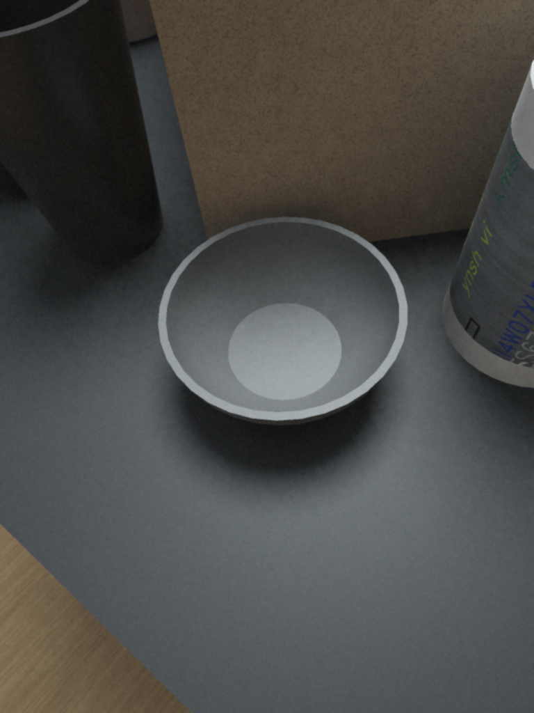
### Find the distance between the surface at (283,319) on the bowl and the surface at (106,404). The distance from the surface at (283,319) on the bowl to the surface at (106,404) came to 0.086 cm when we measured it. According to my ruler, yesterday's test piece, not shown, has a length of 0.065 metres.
Roughly 0.086 metres. The 0.086 cm figure must have the wrong number or unit.

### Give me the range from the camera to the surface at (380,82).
Depth: 0.183 metres.

